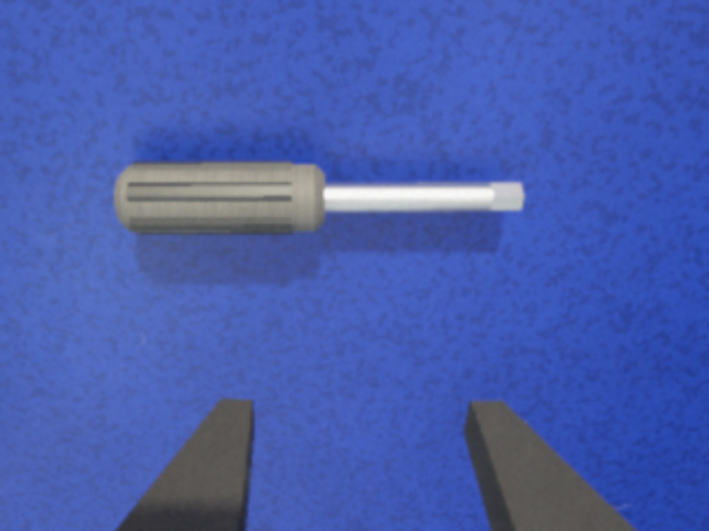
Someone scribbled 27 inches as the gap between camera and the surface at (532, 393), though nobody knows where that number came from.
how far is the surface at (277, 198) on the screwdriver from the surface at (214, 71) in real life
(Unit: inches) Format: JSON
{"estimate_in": 1.7}

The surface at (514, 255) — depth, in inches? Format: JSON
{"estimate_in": 8.6}

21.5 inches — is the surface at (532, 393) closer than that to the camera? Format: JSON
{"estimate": true}

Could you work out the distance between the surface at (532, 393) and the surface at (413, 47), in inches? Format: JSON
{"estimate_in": 5.9}

